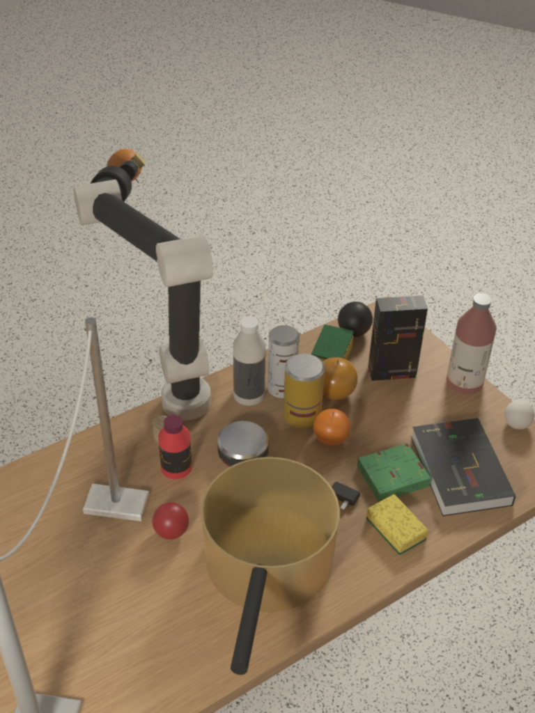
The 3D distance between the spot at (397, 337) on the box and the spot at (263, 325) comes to 1.28 m.
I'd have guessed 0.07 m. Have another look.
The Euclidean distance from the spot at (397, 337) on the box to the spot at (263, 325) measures 1.28 m.
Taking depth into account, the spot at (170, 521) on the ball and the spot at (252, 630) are 0.28 m apart.
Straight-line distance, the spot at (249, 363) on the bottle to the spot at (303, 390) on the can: 0.11 m.
